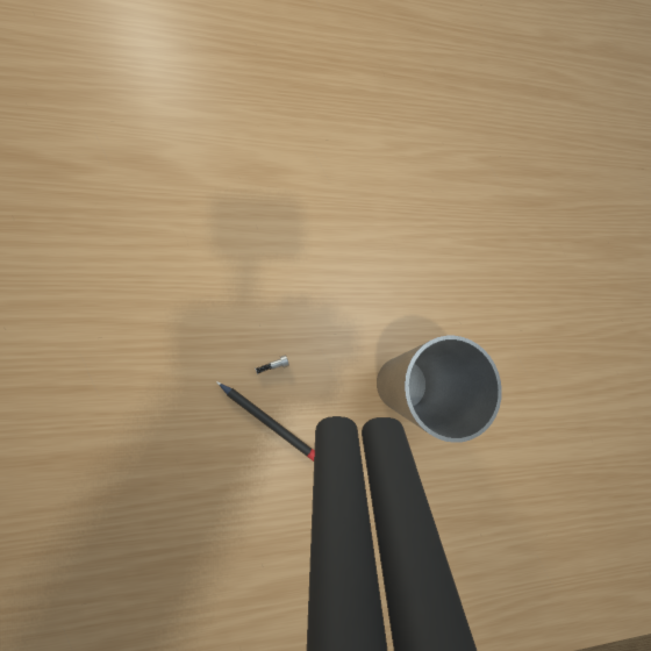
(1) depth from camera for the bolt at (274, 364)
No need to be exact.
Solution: 13 in.
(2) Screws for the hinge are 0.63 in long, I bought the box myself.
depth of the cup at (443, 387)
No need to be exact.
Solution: 13 in.
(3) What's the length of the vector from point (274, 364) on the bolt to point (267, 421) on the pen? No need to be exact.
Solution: 2 in.
